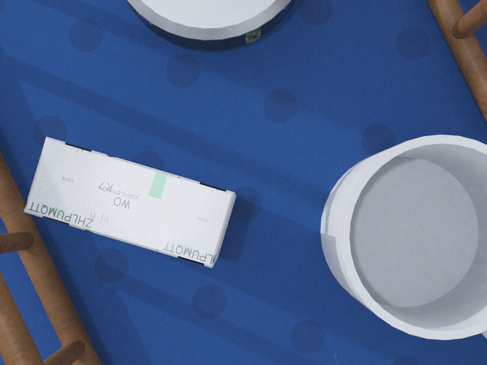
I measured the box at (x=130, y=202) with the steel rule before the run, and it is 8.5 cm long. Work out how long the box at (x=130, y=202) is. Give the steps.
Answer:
Actual size ≈ 8.5 cm (your figure)
There's nothing to calculate: the length is 8.5 cm.
